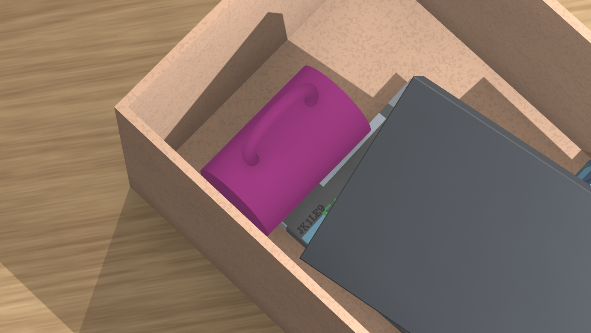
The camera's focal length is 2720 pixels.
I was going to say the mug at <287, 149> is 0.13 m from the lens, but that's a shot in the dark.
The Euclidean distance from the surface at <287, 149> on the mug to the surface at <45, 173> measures 0.19 m.
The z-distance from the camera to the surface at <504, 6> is 1.91 m.
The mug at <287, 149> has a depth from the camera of 1.96 m.
